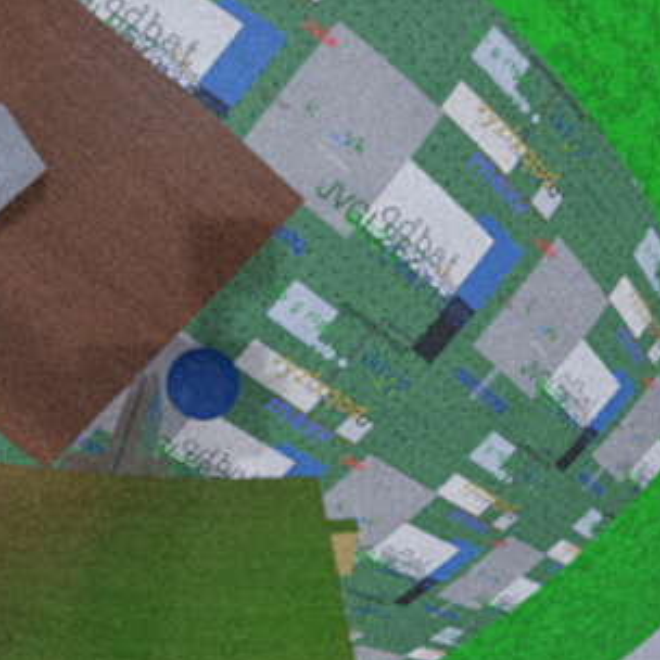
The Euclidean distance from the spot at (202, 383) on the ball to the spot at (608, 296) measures 27.4 cm.
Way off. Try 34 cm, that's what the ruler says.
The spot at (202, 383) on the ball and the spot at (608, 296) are 34 cm apart.
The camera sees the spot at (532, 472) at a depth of 44.2 cm.
